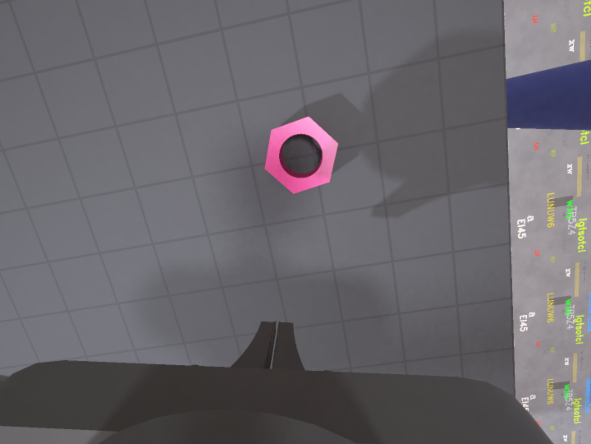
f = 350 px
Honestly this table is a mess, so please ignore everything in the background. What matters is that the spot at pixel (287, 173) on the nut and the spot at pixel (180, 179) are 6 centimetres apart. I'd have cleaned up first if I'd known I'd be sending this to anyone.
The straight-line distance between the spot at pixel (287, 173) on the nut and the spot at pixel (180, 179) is 6 centimetres.
